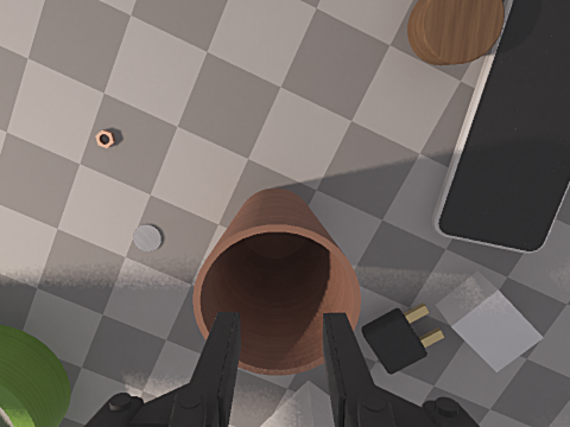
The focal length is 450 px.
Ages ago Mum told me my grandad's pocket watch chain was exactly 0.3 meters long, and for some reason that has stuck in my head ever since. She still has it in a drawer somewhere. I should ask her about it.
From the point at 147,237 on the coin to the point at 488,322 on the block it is 0.221 meters.
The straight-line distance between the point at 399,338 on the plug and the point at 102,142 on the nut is 0.228 meters.
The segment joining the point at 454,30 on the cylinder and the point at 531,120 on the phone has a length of 0.077 meters.
